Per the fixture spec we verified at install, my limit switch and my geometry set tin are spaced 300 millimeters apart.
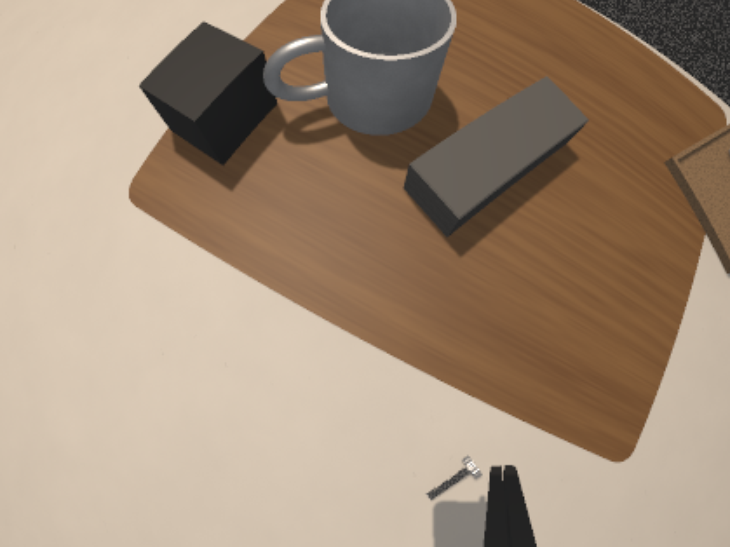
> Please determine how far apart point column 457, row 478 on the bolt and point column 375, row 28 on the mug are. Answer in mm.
290 millimeters.
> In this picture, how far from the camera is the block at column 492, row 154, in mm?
227 millimeters.
